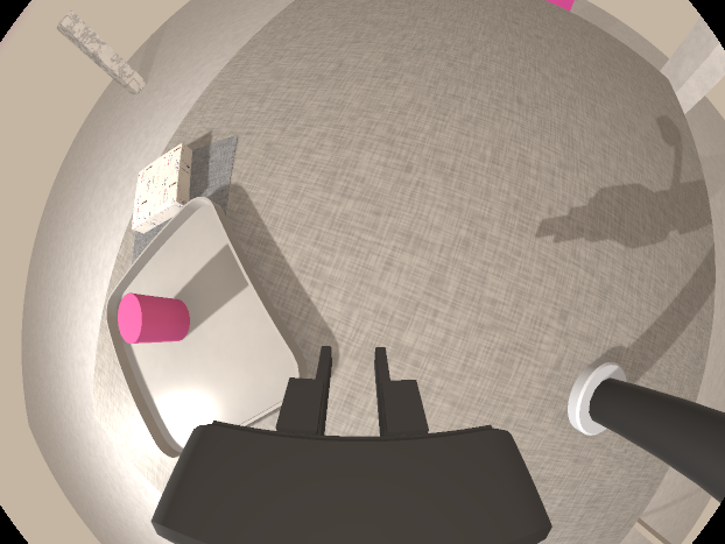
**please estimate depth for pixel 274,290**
It's 279 mm away.

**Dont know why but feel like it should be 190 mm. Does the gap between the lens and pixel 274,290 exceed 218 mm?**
yes

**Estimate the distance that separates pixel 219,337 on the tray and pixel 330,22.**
Somewhere around 586 mm.

